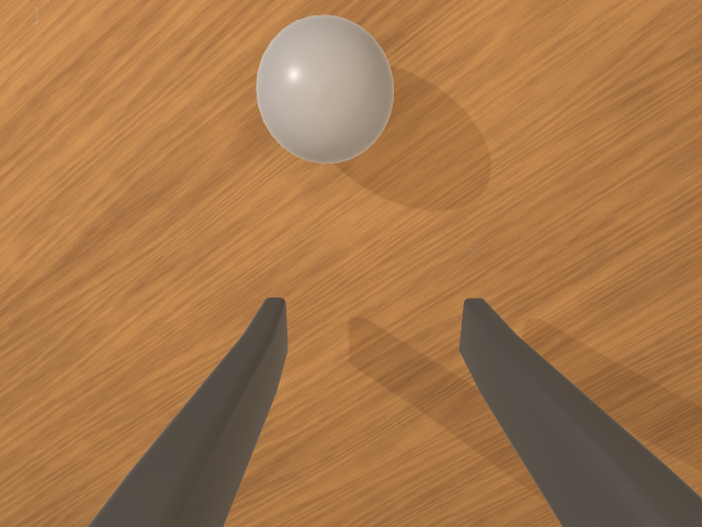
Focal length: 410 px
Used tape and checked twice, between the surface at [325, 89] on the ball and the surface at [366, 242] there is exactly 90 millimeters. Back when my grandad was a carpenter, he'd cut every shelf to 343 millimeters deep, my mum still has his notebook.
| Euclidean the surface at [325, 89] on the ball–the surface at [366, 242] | 90 millimeters |
